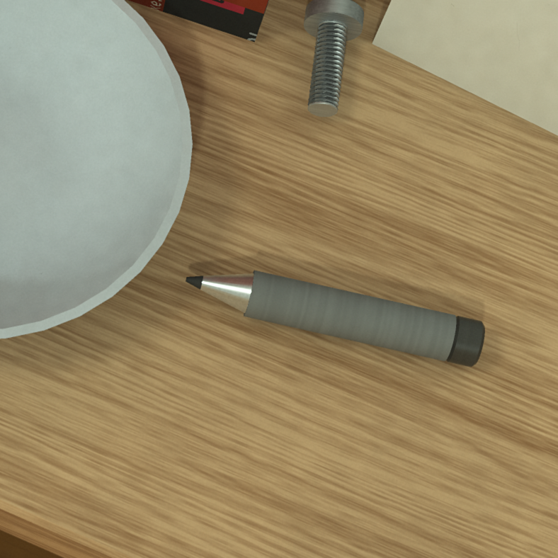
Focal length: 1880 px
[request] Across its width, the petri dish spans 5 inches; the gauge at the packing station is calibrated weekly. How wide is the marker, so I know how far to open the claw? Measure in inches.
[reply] 0.6 inches
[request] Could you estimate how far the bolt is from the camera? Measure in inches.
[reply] 23.7 inches
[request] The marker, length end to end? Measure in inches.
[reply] 3.6 inches
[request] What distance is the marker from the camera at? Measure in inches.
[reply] 22.5 inches
